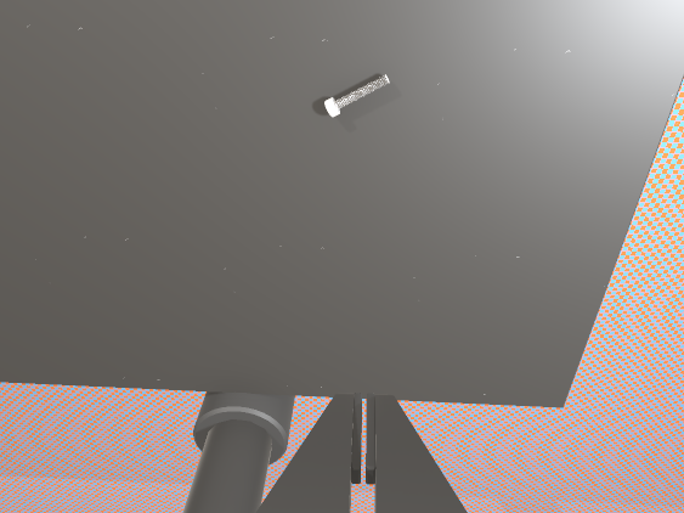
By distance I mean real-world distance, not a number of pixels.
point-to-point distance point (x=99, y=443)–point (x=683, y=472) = 187.2 centimetres.
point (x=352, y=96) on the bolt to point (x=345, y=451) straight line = 26.9 centimetres.
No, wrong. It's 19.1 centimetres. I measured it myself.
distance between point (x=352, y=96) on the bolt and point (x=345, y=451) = 19.1 centimetres.
